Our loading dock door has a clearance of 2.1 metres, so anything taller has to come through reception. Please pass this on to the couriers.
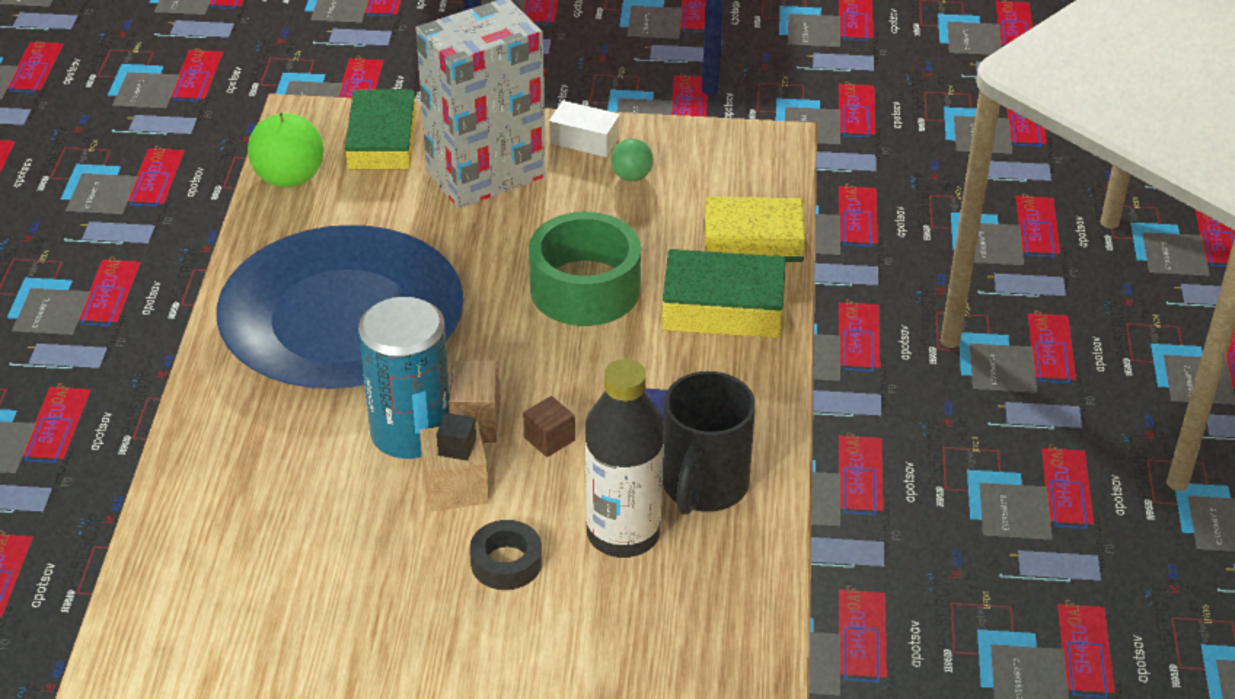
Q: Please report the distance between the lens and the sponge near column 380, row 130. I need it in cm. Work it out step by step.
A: True size ≈ 6.1 cm
Edge pixels: (348, 129), (414, 129)
Size in the image = 414 − 348 = 66 px
Focal length ≈ 2010 px
Distance from the camera = focal length × true size ÷ size in the image = 2010 × 6.1 ÷ 66 = 185.8 cm
